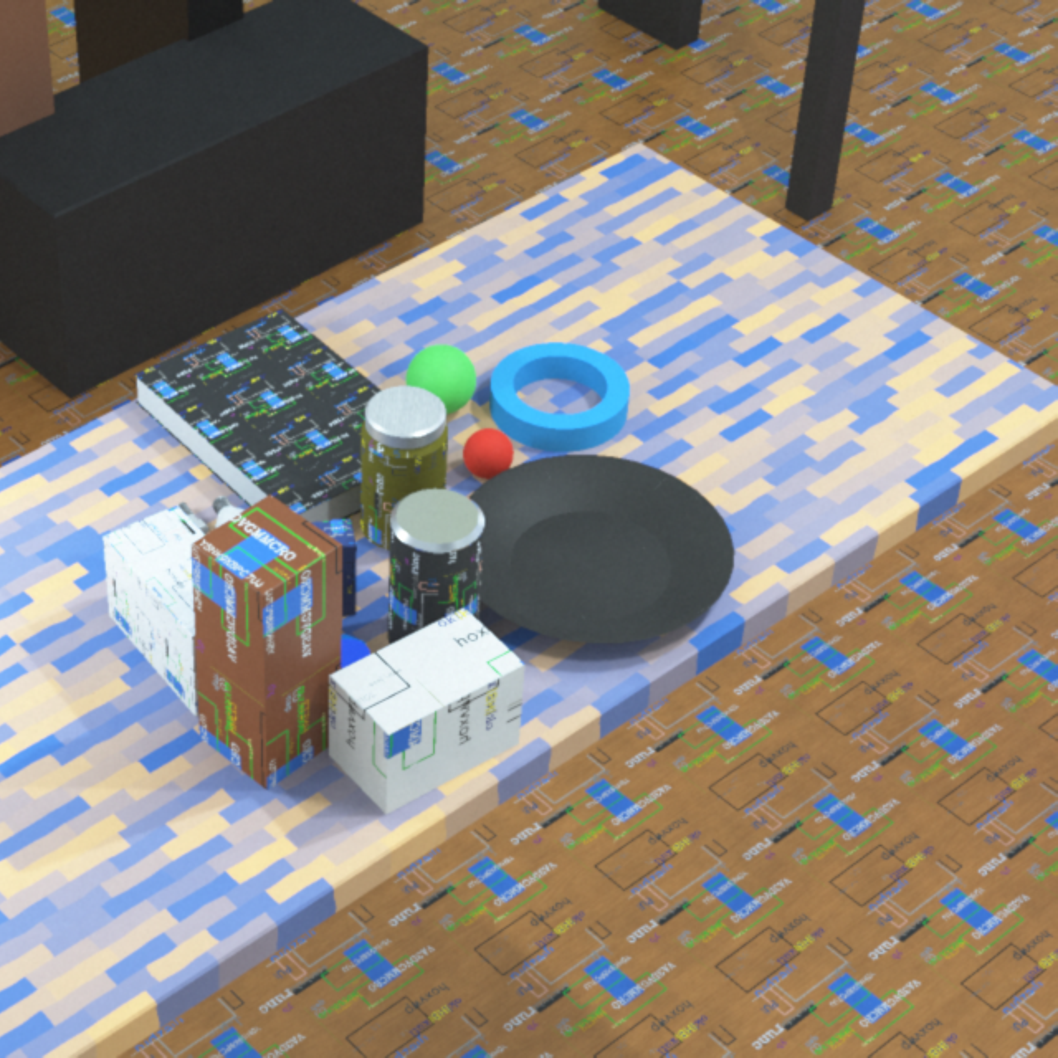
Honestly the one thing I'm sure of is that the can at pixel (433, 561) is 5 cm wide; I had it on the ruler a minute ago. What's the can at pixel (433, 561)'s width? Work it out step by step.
Physical size ≈ 5.0 cm (given)
There's nothing to calculate: the width is 5.0 cm.
